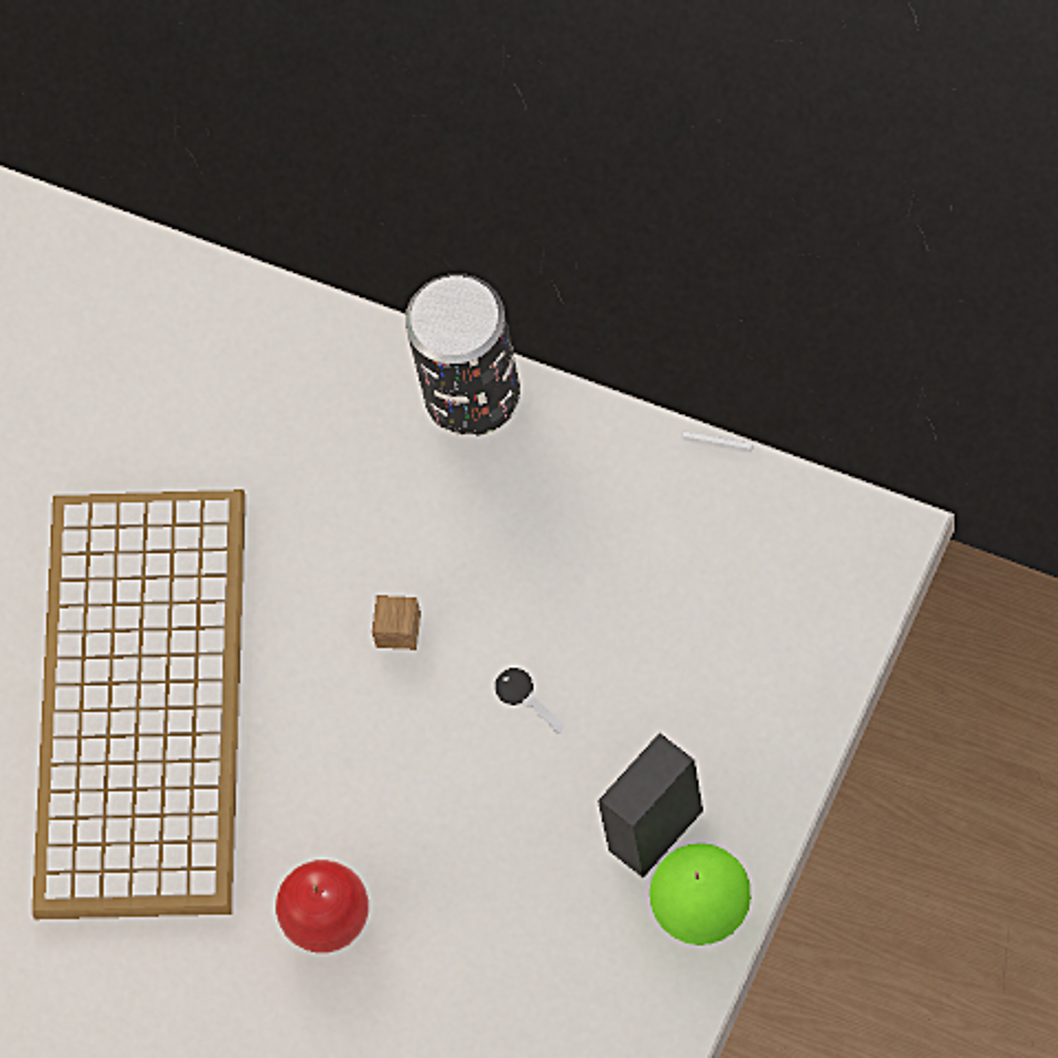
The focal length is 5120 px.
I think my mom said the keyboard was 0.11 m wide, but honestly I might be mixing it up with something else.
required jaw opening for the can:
0.06 m
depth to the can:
3.37 m
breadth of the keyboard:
0.13 m
